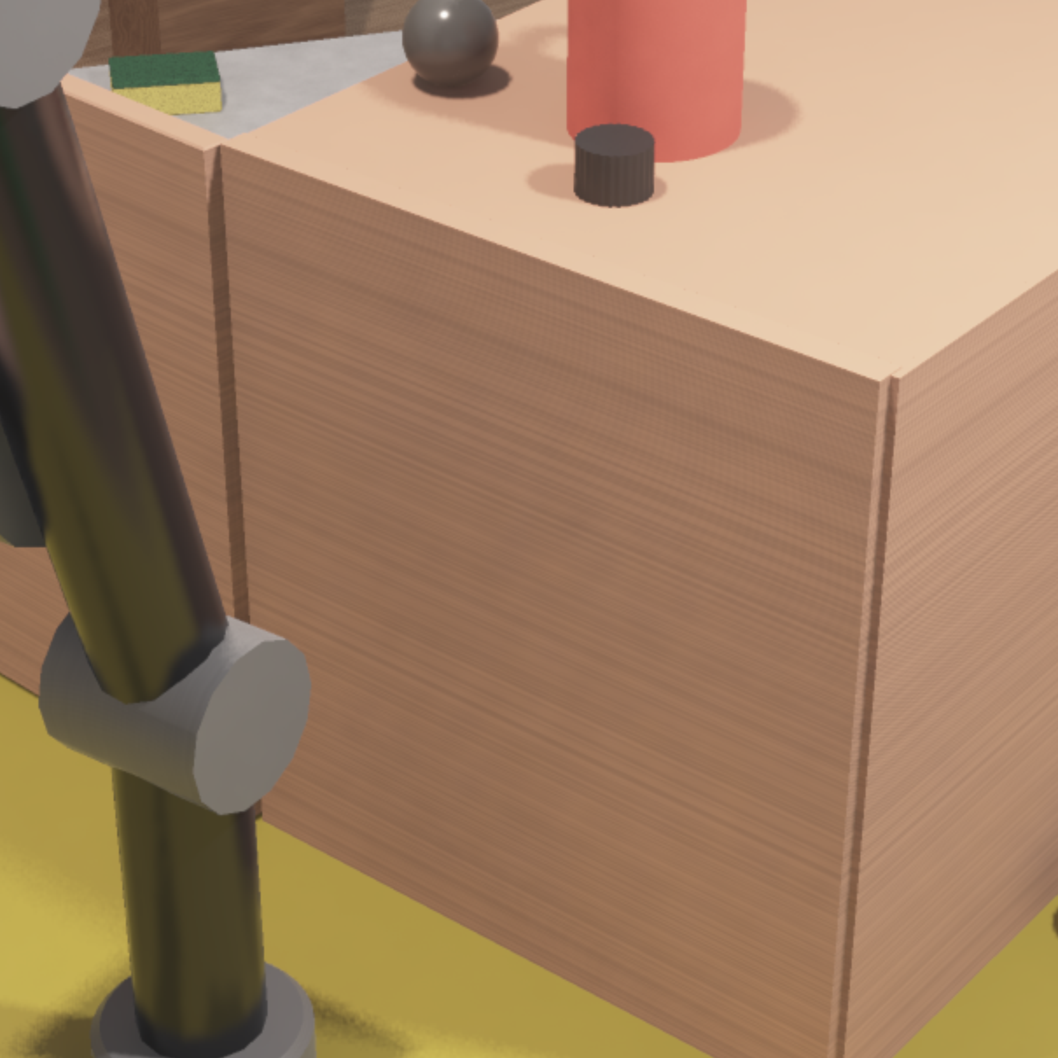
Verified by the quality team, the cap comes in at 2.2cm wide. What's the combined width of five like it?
11cm
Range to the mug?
79.3cm
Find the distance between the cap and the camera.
78.3cm
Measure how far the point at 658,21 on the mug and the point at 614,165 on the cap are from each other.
4.5cm
